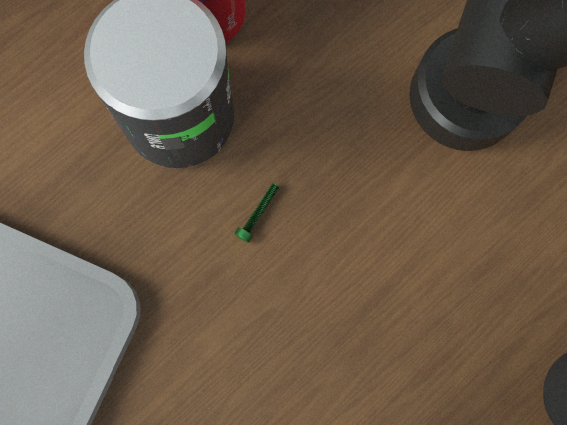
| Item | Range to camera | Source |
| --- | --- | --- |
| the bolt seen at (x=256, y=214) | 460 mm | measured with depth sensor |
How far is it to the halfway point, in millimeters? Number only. 230
